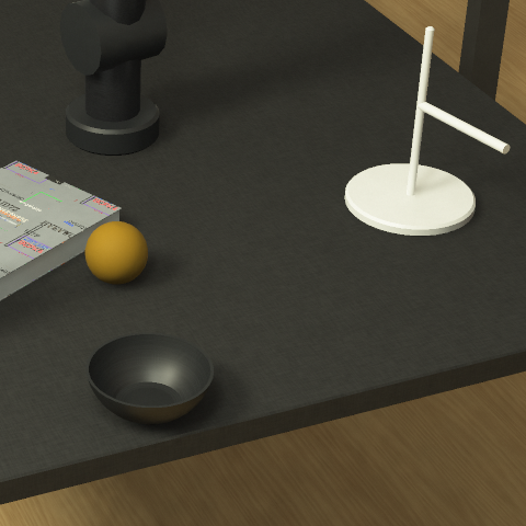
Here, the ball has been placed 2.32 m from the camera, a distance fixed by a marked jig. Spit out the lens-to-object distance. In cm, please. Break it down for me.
Depth = 232.0 cm (as stated)
Answer: 232.0 cm
